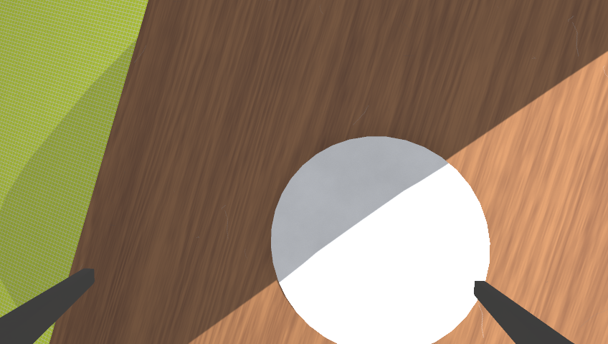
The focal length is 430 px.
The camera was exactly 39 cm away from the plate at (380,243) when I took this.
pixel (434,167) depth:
37.1 cm
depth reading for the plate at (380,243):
39 cm
